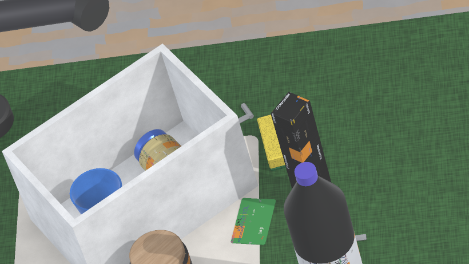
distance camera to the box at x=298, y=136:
12 ft.
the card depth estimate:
12 ft.
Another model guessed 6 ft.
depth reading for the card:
12 ft.
